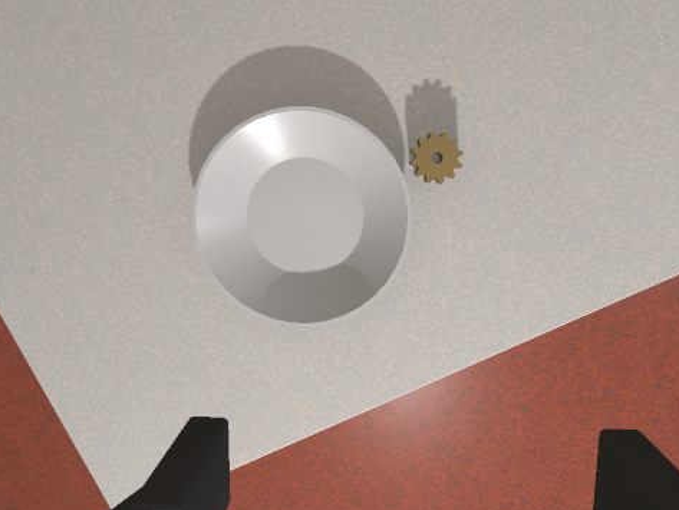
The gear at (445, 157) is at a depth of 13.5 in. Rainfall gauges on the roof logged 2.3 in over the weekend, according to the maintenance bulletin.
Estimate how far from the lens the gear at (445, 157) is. 13.5 in
